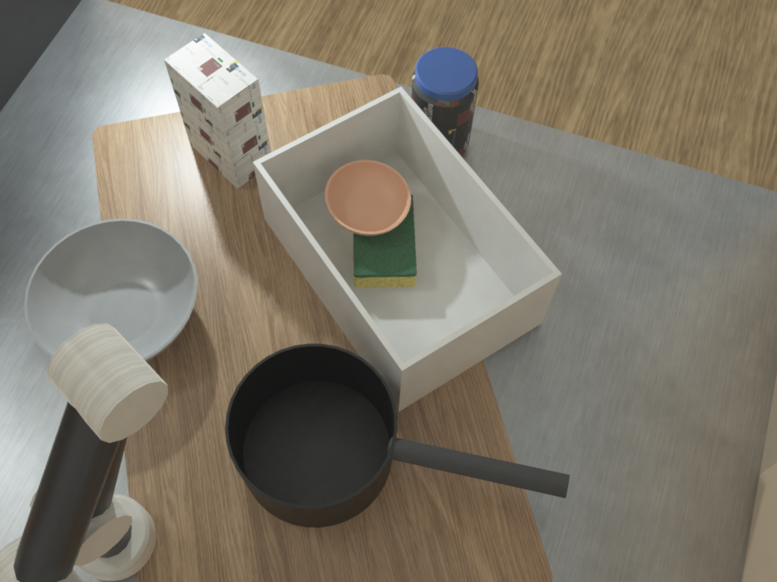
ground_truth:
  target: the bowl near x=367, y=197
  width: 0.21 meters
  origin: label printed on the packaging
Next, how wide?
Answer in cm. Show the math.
Real size ≈ 21.0 cm, as given
So the width is 21.0 cm.
